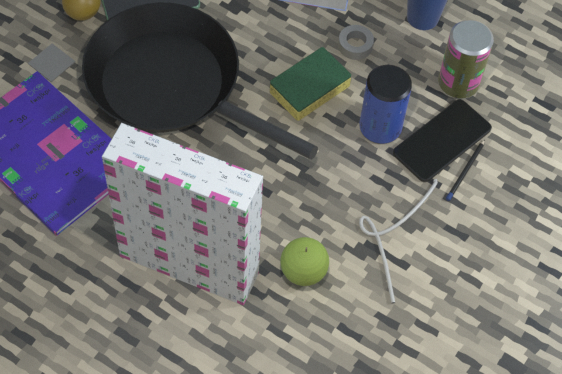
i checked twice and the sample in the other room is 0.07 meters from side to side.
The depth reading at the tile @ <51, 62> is 1.86 meters.
